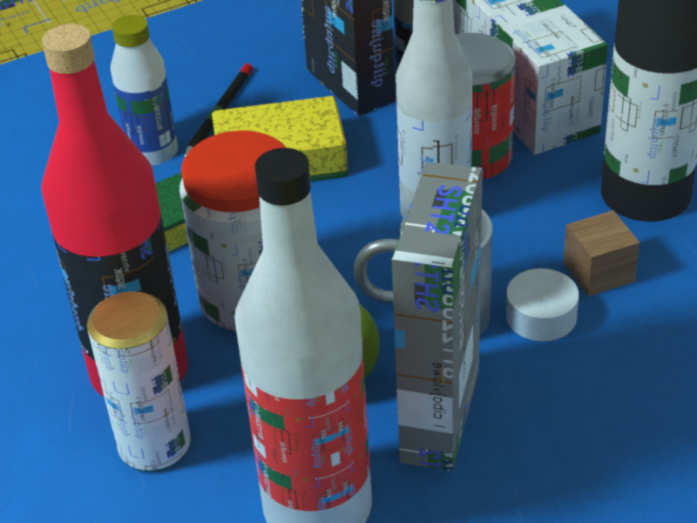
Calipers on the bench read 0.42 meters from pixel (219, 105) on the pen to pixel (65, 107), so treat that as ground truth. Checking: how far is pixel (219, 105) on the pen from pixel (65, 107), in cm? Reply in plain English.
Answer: Between pixel (219, 105) on the pen and pixel (65, 107), the distance is 42 centimeters.
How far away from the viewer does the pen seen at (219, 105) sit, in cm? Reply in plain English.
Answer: The depth of the pen seen at (219, 105) is 131.8 centimeters.
